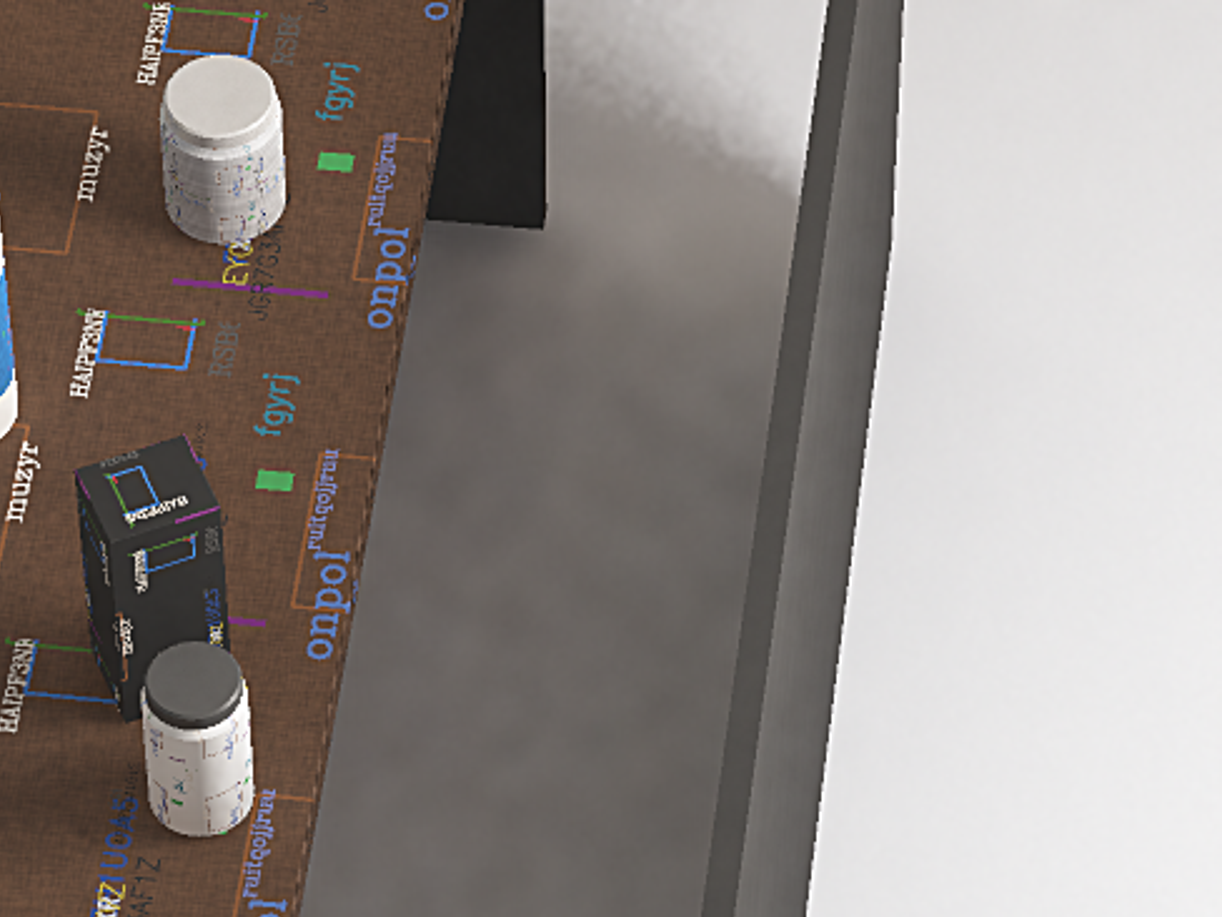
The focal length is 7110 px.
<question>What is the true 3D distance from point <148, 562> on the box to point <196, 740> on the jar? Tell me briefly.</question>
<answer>Around 0.4 ft.</answer>
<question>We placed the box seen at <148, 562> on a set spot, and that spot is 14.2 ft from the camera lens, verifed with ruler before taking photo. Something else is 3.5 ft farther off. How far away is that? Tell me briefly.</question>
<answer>That would be 17.7 ft.</answer>
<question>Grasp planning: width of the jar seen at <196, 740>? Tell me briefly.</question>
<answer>0.2 ft wide.</answer>
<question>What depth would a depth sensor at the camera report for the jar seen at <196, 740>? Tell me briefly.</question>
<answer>The camera is 14.1 ft from the jar seen at <196, 740>.</answer>
